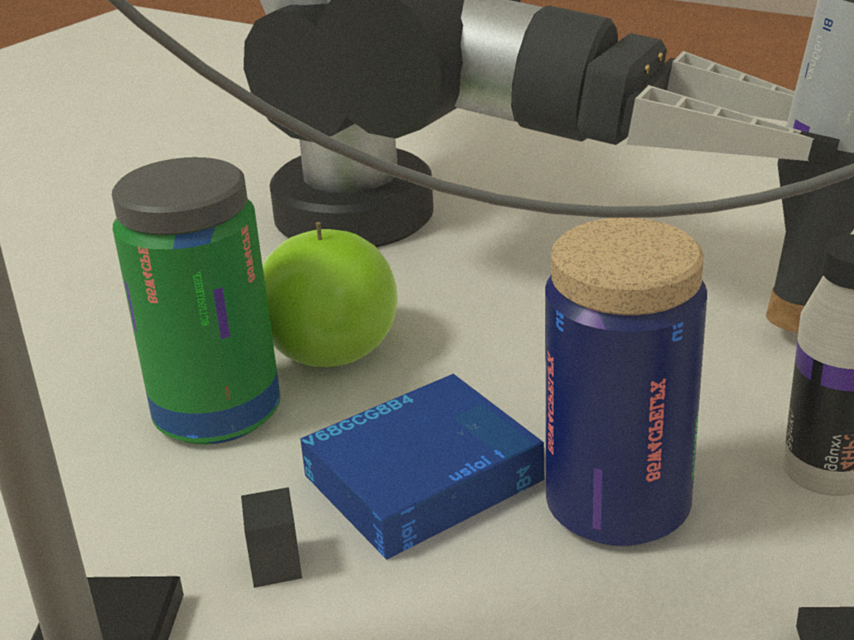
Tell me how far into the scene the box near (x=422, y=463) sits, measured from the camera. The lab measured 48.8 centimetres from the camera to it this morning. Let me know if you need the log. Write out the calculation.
Depth ≈ 48.8 cm (your figure)
Answer: 48.8 cm
